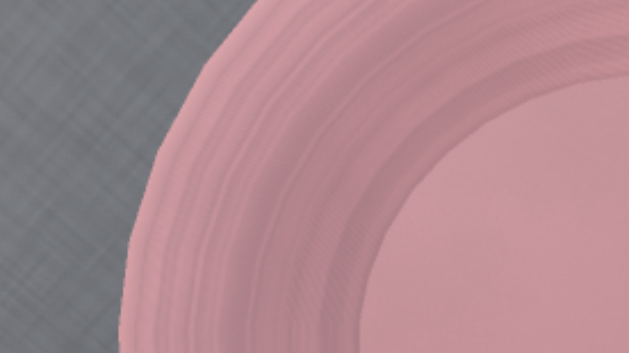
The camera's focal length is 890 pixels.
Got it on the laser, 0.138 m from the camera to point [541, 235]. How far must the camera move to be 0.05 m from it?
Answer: 0.088 m
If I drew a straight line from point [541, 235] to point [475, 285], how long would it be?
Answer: ~0.013 m
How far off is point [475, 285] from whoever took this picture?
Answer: ~0.141 m
